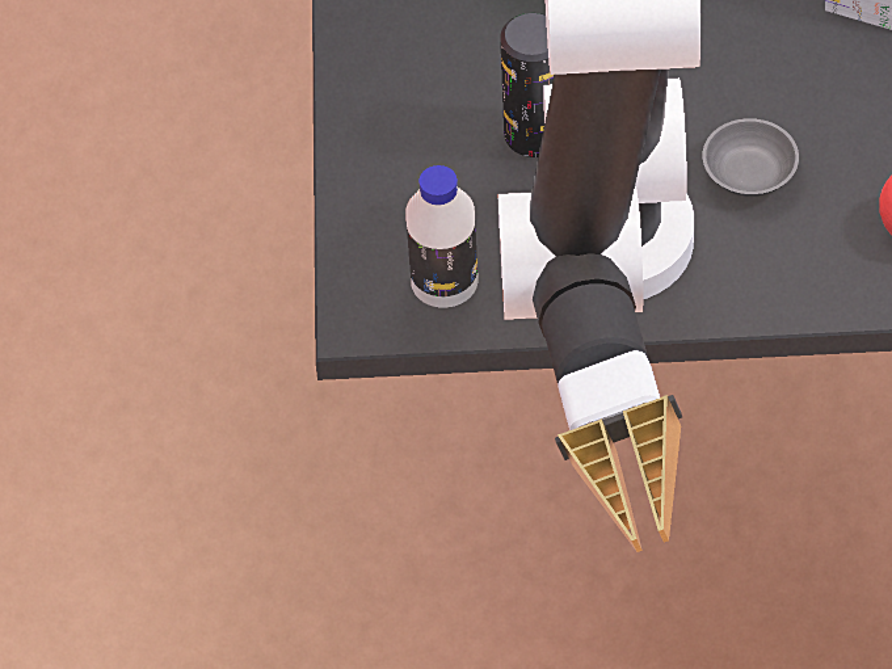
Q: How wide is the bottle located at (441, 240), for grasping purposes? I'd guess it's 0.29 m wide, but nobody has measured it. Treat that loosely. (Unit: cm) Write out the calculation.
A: Distance from the camera ≈ 285.8 cm
Opposite edges: (408, 238), (475, 234)
Apparent size = √((475 − 408)² + (238 − 234)²) = 67 px
Focal length ≈ 3560 px
Physical size = distance from the camera × apparent size ÷ focal length = 285.8 × 67 ÷ 3560 = 5.4 cm
